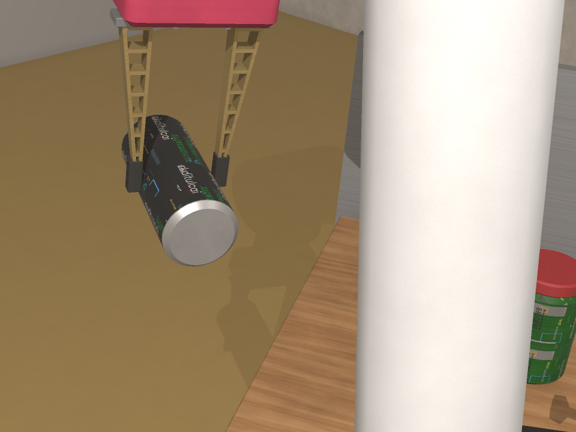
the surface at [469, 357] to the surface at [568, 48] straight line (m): 3.5
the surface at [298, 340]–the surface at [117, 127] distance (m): 2.245
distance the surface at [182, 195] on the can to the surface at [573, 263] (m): 0.498
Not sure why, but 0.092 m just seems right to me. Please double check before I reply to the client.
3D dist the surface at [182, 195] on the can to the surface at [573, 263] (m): 0.498
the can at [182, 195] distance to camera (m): 0.591
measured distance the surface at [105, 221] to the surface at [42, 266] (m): 0.278
